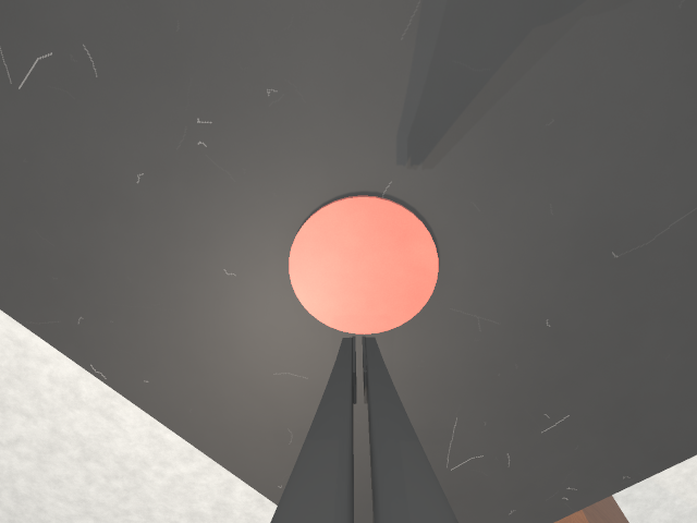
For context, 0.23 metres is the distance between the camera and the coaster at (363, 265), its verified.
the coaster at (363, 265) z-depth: 0.23 metres
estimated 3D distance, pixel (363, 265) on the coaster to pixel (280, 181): 0.07 metres
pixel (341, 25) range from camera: 0.19 metres
